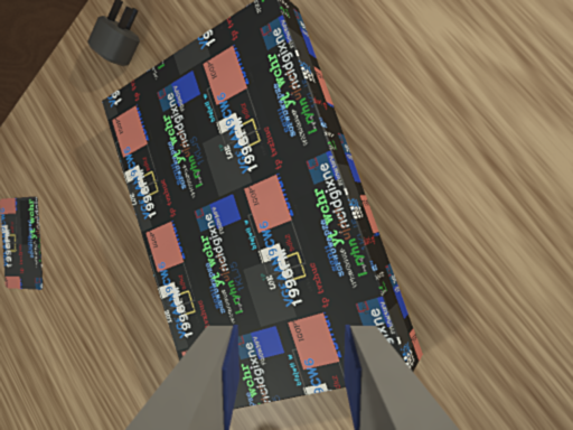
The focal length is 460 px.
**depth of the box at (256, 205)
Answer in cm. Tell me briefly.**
Looks like 28.1 centimetres.

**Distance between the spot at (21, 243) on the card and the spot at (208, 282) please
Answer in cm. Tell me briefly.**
Just about 24 centimetres.

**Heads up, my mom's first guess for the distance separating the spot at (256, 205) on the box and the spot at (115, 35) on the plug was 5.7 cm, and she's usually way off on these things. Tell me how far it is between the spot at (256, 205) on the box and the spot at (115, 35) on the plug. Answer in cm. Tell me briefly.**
Roughly 17.6 centimetres.

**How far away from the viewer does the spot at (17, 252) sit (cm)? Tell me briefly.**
The spot at (17, 252) sits about 43.6 centimetres away.

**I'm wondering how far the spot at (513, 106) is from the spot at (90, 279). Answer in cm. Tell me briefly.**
Just about 34.6 centimetres.

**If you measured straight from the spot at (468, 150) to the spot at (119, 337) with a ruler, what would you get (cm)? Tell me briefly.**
That's roughly 30.5 centimetres.

